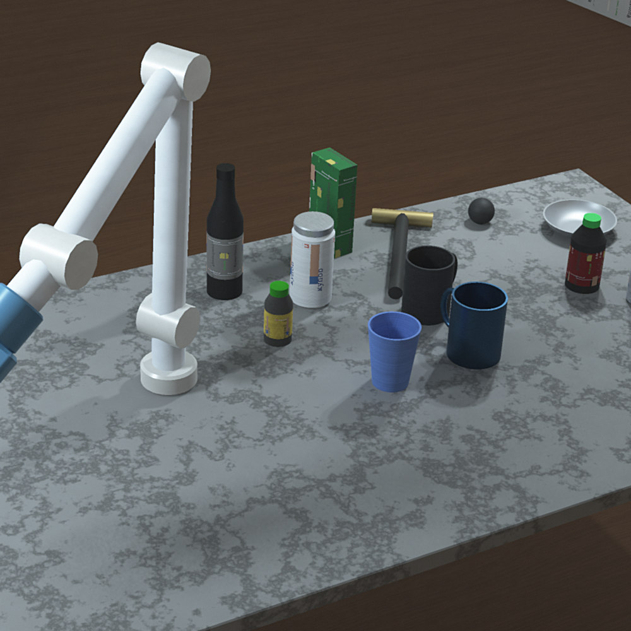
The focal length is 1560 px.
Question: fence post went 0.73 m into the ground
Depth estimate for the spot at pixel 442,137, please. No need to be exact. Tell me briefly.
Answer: Roughly 4.7 m.

